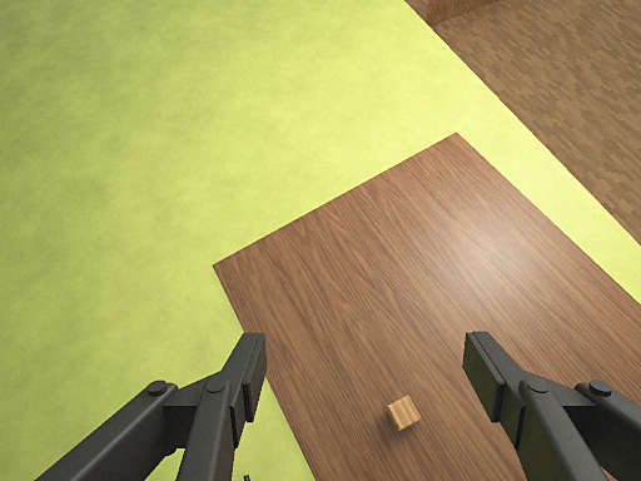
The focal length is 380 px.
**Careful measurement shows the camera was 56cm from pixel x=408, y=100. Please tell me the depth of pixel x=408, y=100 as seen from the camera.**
56cm

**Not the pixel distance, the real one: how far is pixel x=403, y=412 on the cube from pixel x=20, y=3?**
105.2cm

